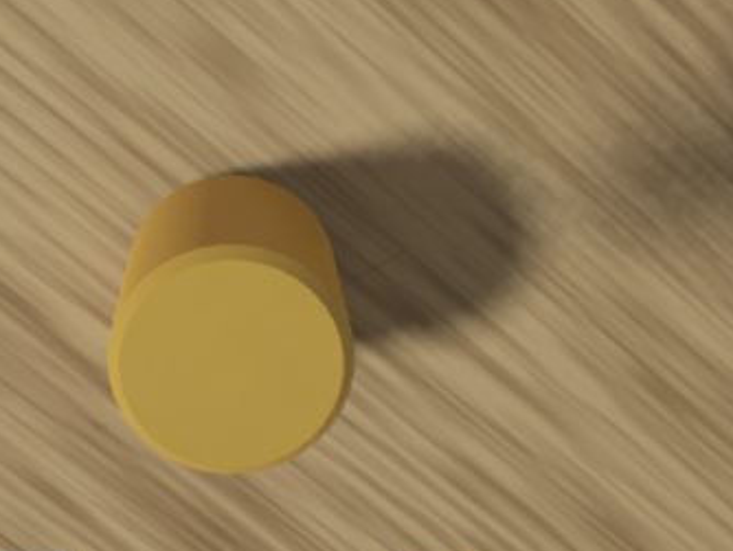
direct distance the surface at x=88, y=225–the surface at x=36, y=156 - 1.2 centimeters.
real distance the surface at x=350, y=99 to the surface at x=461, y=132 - 1.6 centimeters.
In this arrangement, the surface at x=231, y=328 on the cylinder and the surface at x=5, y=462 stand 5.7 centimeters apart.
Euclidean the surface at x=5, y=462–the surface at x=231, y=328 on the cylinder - 5.7 centimeters.
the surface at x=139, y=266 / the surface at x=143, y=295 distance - 0.9 centimeters.
